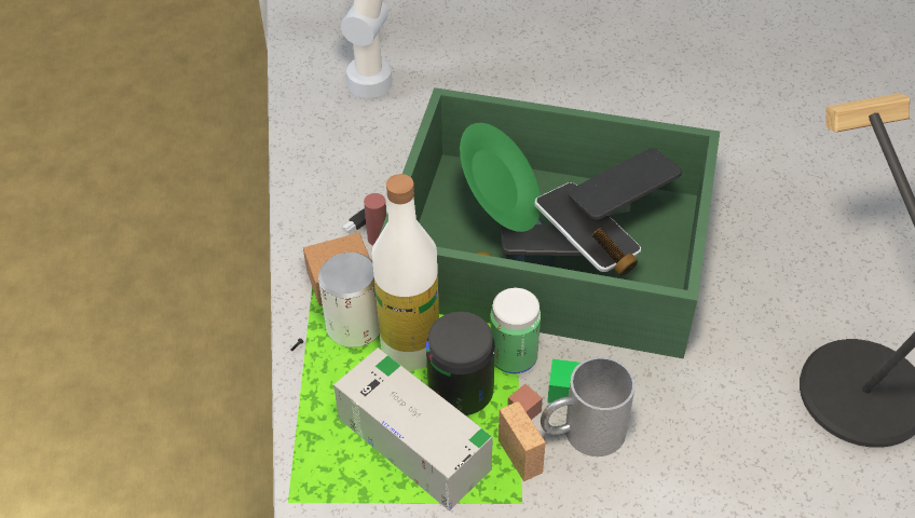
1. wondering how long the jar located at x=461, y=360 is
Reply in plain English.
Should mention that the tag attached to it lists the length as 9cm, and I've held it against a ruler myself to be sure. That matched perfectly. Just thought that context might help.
The stated value is 9cm.
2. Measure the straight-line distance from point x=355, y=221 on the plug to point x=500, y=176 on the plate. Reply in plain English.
16cm
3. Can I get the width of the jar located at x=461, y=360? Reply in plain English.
6cm
